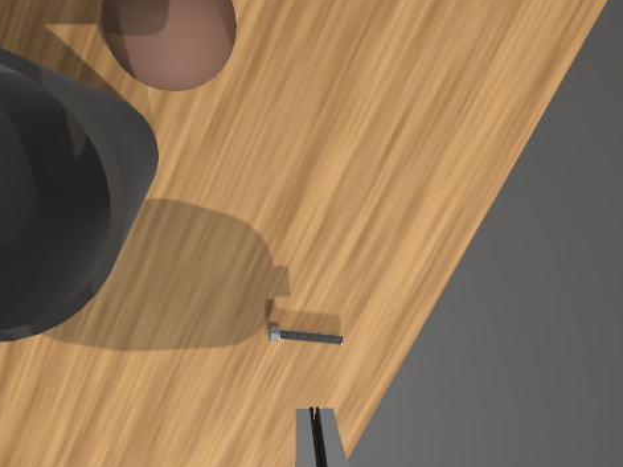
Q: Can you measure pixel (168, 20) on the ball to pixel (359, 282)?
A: 12.8 cm
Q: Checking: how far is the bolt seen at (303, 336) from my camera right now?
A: 20.1 cm
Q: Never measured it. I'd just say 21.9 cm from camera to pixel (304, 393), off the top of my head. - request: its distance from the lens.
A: 21.4 cm
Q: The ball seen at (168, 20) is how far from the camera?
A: 12.4 cm
